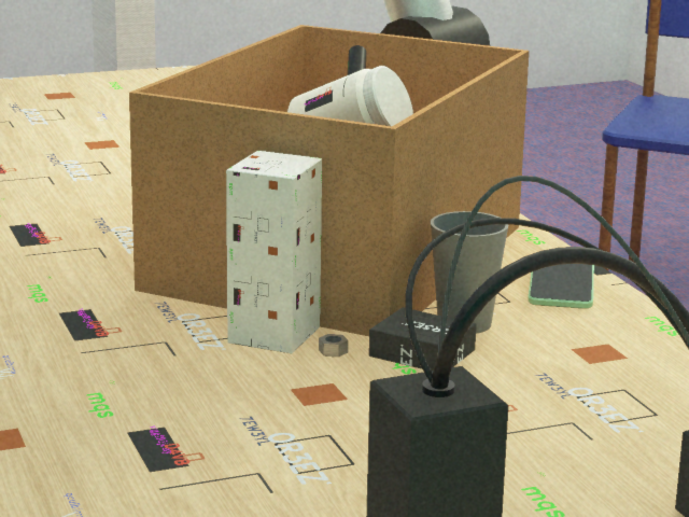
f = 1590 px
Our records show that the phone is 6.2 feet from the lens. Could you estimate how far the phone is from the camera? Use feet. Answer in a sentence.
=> The range from the camera to the phone is 6.2 feet.
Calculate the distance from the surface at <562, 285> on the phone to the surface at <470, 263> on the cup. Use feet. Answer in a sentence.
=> Taking depth into account, the surface at <562, 285> on the phone and the surface at <470, 263> on the cup are 0.7 feet apart.
